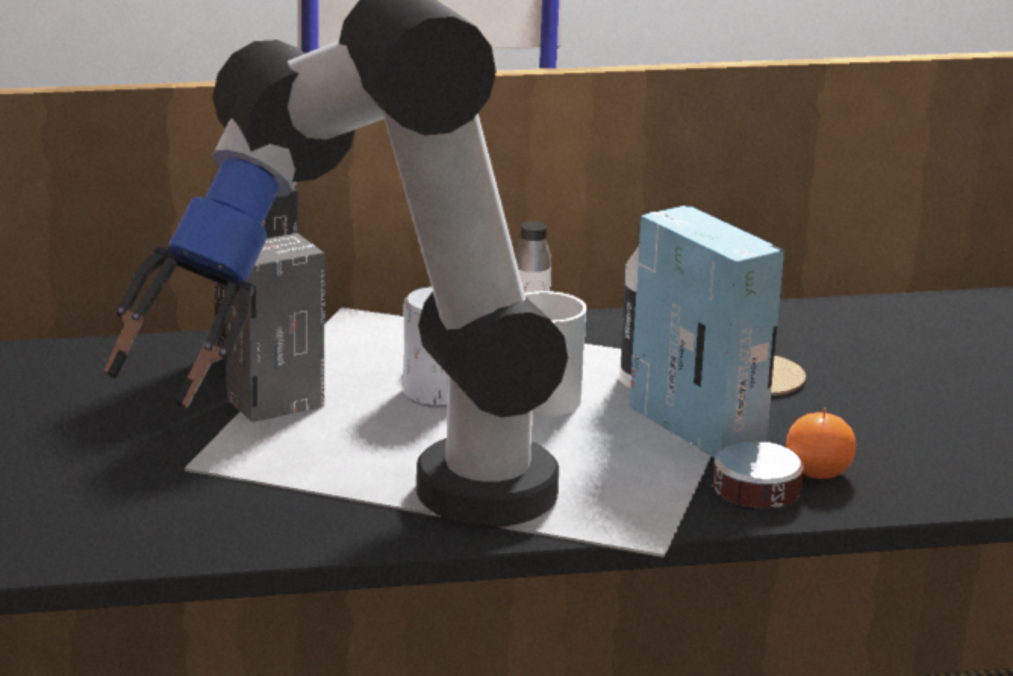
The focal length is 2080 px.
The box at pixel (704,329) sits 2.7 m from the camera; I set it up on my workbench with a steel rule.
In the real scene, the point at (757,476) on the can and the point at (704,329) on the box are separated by 0.2 m, point to point.
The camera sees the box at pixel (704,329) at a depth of 2.7 m.
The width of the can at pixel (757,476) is 0.1 m.
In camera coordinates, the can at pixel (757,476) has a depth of 2.6 m.
